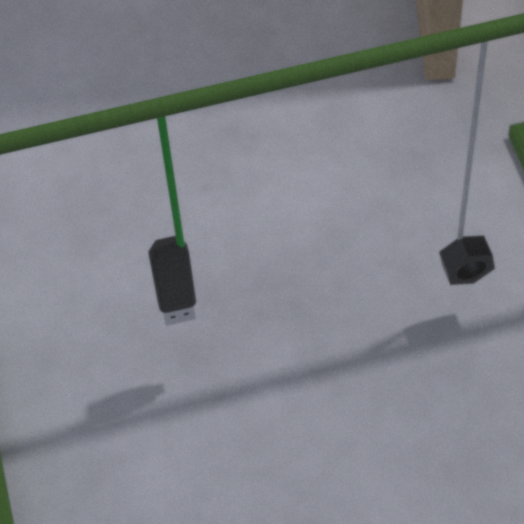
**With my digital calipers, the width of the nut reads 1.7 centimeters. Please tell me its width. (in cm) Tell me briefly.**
1.7 centimeters, as you mentioned.

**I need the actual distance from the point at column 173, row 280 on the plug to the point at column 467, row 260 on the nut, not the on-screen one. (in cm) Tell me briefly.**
10.2 centimeters

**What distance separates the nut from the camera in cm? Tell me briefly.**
It's 50.9 centimeters away.

